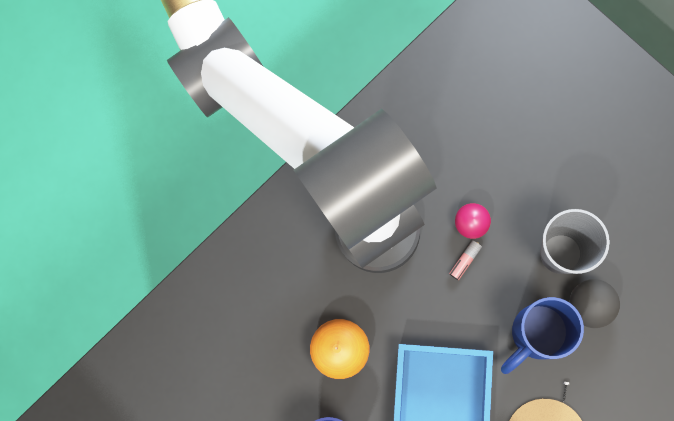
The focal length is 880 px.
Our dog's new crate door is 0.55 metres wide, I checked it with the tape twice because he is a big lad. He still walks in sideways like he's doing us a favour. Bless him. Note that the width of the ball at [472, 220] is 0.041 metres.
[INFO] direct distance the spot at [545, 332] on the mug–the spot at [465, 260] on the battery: 0.125 metres
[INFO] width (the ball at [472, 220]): 0.041 metres
